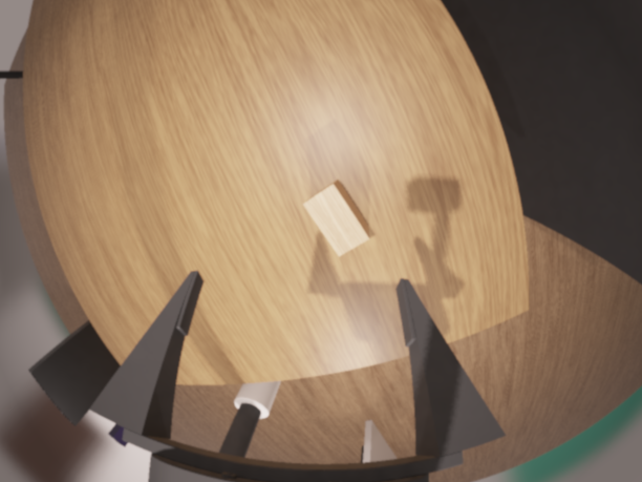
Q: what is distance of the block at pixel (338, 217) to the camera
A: That's 11.4 in.
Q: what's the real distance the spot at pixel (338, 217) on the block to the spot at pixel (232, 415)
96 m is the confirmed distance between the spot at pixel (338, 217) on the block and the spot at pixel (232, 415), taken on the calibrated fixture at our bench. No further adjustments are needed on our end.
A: That 96 m doesn't fit this picture. I'd estimate 96.1 in.
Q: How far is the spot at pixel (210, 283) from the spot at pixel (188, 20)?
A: approx 18.4 in
